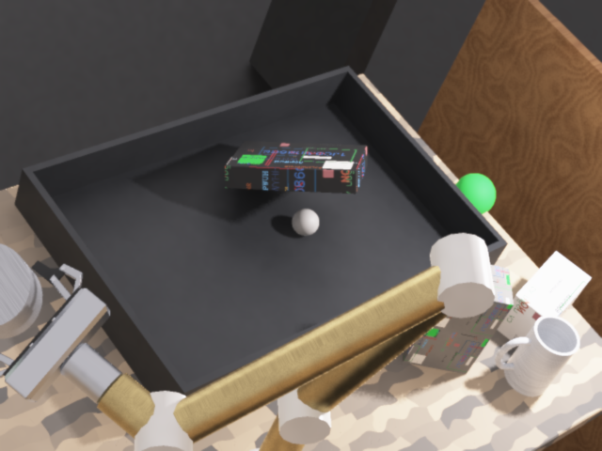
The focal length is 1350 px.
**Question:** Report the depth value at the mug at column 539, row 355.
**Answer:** about 6.2 feet

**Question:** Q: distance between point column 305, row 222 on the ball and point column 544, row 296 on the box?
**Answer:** about 1.2 feet

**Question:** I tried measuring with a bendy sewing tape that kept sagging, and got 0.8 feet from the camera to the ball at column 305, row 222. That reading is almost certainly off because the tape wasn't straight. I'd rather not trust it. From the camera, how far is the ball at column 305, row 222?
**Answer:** about 6.5 feet

